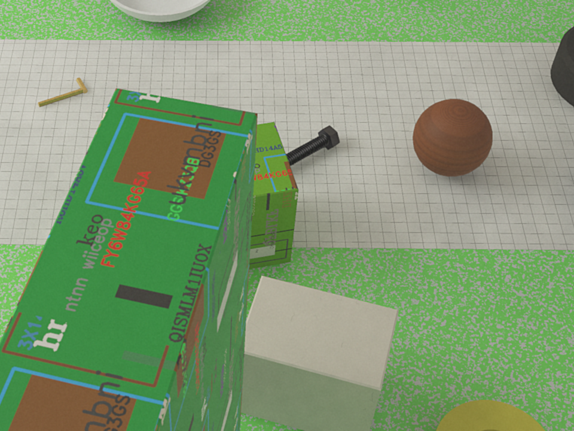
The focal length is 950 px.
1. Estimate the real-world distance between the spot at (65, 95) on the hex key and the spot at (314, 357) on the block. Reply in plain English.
The direct distance between the spot at (65, 95) on the hex key and the spot at (314, 357) on the block works out to 338mm.
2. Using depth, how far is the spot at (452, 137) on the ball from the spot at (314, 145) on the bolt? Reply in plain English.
The 3D distance between the spot at (452, 137) on the ball and the spot at (314, 145) on the bolt comes to 103mm.
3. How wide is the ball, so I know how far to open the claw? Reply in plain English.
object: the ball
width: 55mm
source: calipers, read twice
Edge to edge, the ball spans 55mm.
